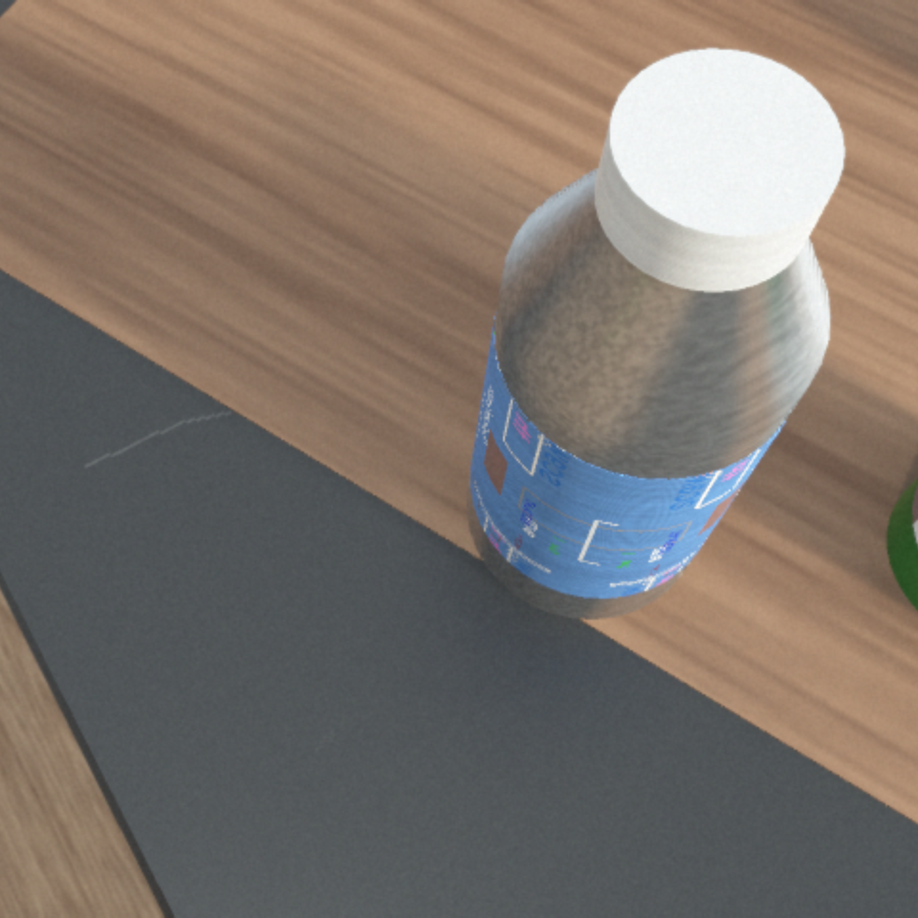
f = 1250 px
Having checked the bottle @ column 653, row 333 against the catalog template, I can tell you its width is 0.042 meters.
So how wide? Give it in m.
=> 0.042 meters
